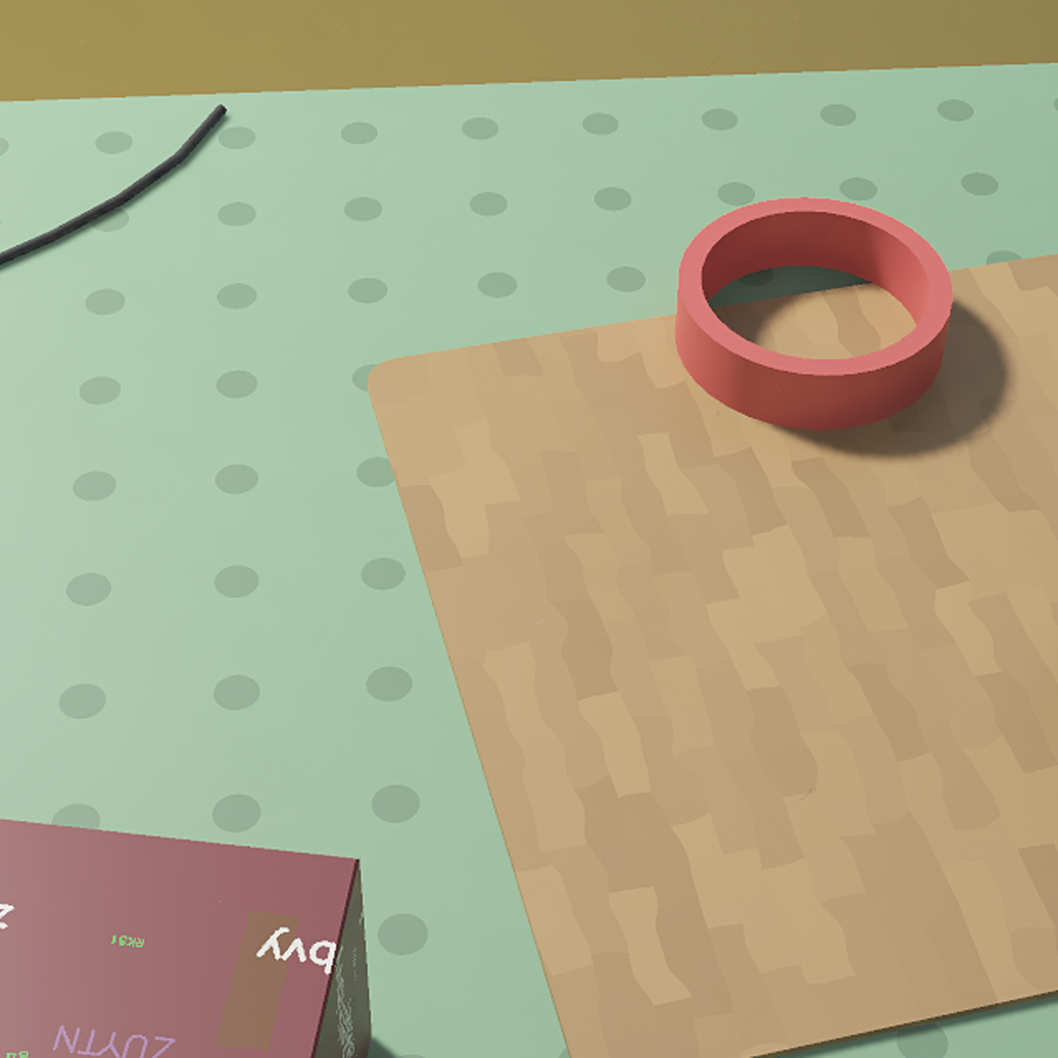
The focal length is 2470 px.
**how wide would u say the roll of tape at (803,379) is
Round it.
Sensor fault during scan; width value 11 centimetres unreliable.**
9 centimetres

